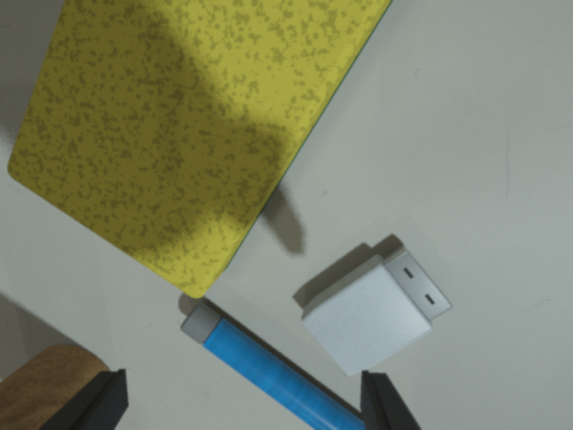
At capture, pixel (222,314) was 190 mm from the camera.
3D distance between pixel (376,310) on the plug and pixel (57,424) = 116 mm
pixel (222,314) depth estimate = 190 mm
